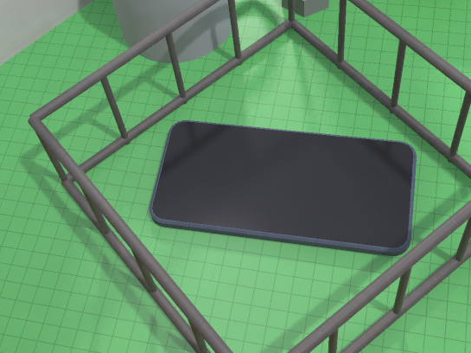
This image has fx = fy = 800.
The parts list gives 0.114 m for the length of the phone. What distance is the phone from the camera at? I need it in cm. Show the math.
Physical size = 11.4 cm (given)
Opposite edges: (159, 169), (413, 201)
Size in the image = √((413 − 159)² + (201 − 169)²) = 256 px
Distance = focal length × physical size ÷ size in the image = 800 × 11.4 ÷ 256 = 35.6 cm
